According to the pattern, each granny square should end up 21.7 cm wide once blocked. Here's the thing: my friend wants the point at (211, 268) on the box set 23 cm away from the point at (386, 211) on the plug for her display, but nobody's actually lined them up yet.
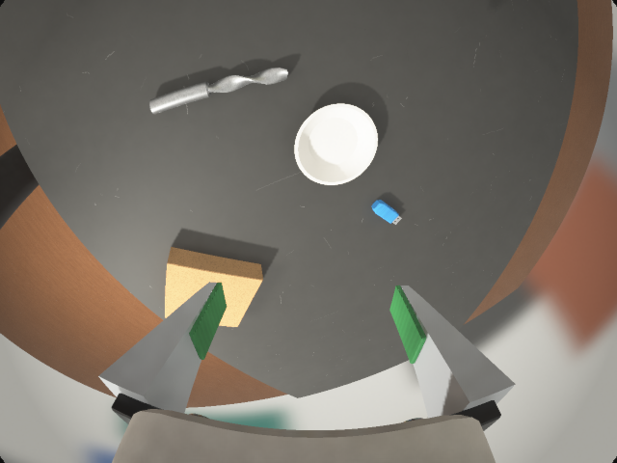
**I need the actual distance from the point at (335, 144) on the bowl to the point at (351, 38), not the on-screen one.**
9.8 cm

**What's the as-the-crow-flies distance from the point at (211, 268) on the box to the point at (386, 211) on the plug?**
20.8 cm

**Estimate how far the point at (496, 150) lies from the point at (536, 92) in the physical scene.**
13.7 cm

